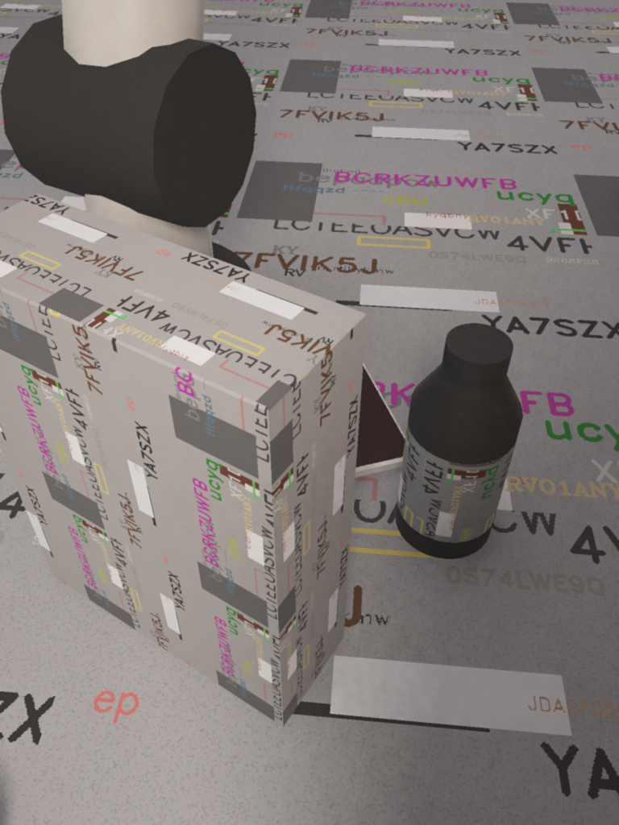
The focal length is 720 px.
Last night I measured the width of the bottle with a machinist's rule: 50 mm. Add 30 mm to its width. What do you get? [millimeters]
It works out to 80 mm.
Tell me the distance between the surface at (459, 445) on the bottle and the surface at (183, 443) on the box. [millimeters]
I get 147 mm.
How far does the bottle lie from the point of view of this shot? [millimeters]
It's 322 mm away.
